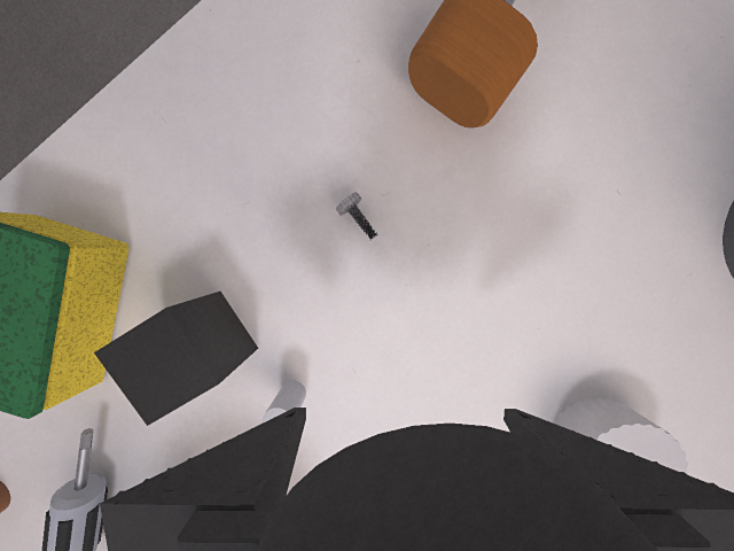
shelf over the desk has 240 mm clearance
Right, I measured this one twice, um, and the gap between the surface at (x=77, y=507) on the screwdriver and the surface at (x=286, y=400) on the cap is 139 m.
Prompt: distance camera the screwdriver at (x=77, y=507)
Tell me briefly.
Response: It's roughly 149 mm from the lens.

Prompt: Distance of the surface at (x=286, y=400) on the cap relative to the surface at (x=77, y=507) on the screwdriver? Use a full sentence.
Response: About 139 mm, going by the photo. Is 139 m a typo?

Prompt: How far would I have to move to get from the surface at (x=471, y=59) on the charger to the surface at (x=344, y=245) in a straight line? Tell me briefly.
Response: Straight line: 97 mm.

